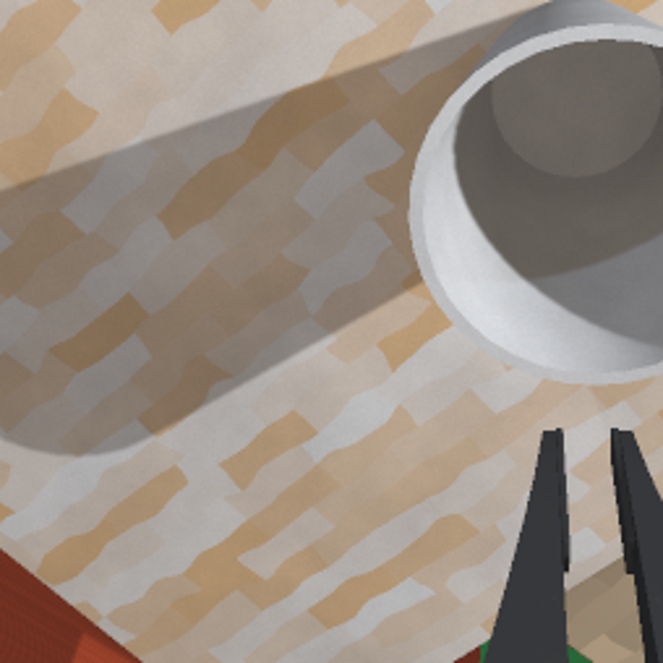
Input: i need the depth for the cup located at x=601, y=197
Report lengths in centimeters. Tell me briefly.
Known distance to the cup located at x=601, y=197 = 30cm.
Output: I'll go with the given 30 cm.
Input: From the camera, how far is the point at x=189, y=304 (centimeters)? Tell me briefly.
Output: The camera is 36.2 cm from the point at x=189, y=304.
